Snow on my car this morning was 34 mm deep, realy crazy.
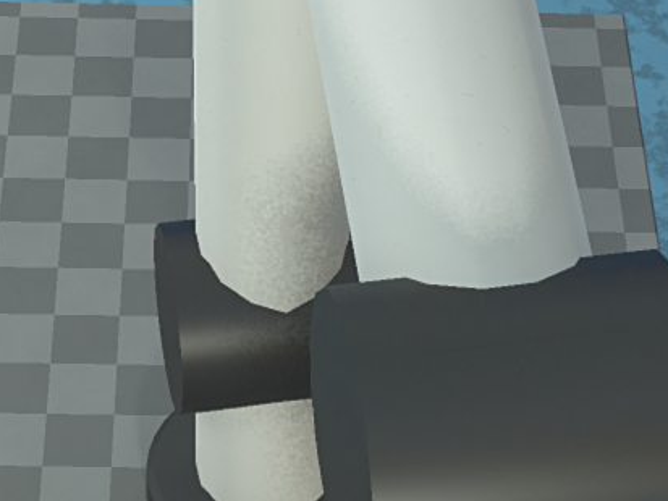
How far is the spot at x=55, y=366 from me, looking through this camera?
1423 mm.
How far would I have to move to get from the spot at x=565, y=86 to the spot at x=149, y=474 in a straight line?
432 mm.
